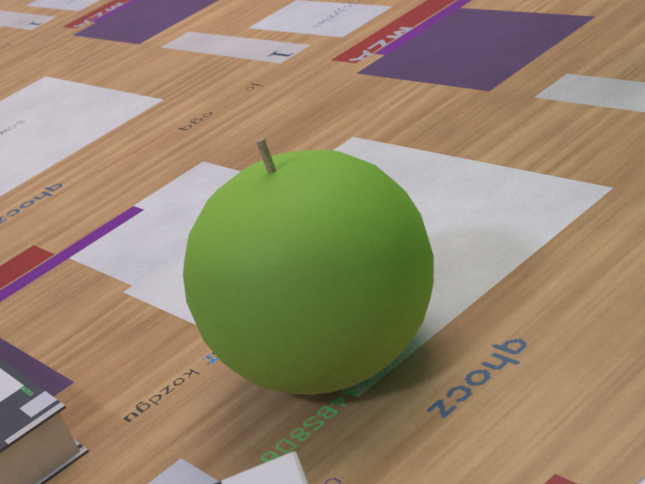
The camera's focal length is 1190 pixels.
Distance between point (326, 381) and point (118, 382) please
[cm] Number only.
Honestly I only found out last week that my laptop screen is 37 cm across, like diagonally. 9.3
